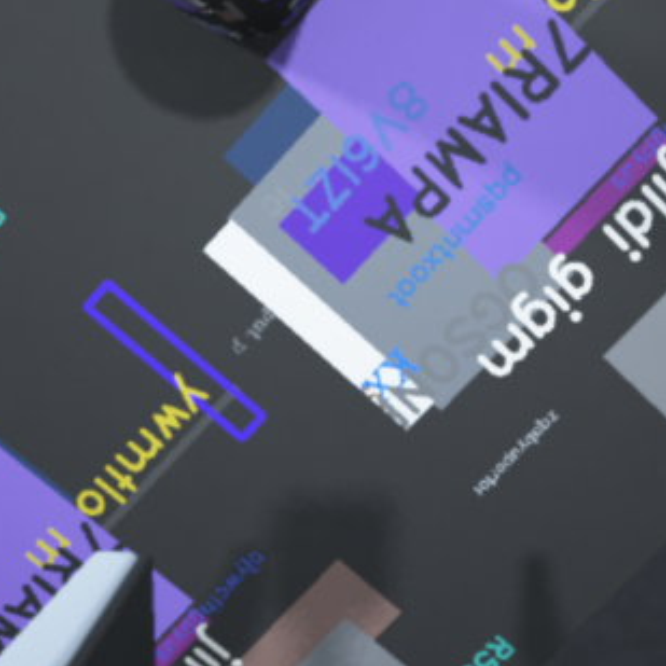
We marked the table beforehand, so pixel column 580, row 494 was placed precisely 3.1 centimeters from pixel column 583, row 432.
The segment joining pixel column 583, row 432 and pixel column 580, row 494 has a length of 3.1 centimeters.
